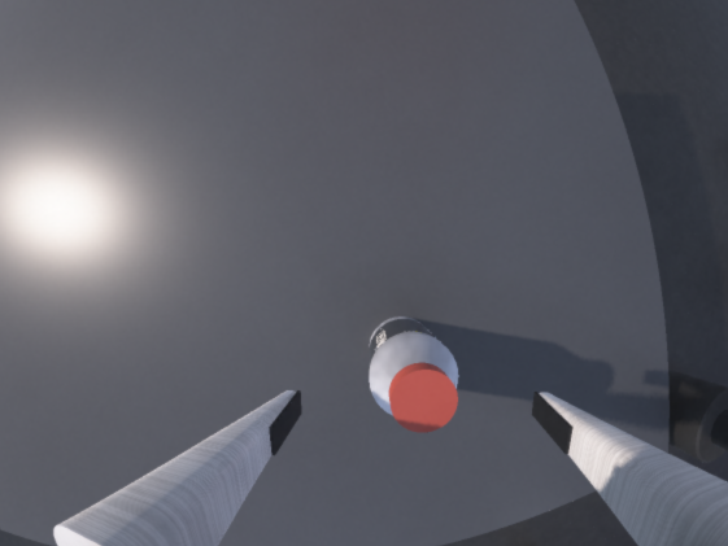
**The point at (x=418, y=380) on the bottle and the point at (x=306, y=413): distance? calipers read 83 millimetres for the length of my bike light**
About 155 millimetres

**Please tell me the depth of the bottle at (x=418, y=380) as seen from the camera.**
About 158 millimetres

